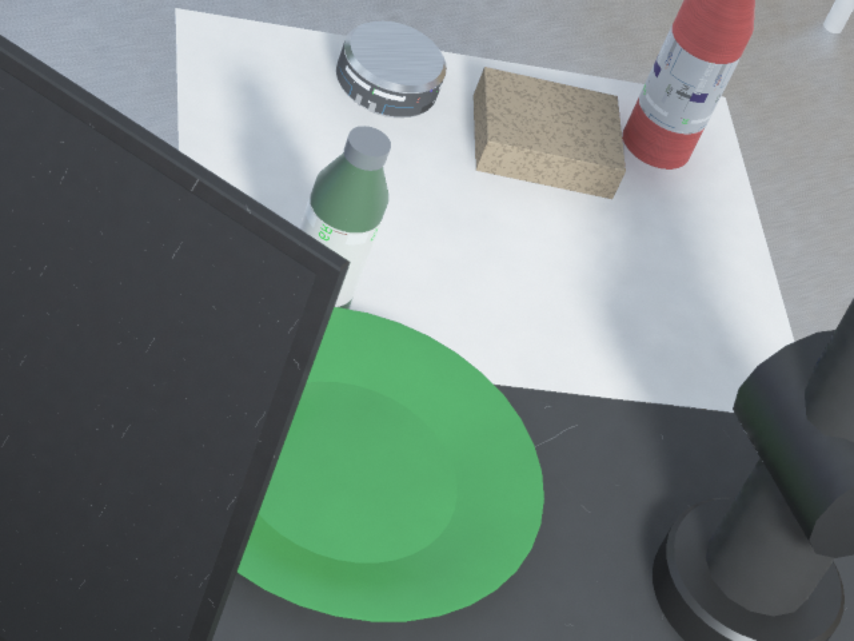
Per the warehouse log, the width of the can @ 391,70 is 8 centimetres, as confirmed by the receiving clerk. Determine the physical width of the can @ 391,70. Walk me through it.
Real span = 8.0 cm (as stated)
There's nothing to calculate: the width is 8.0 cm.
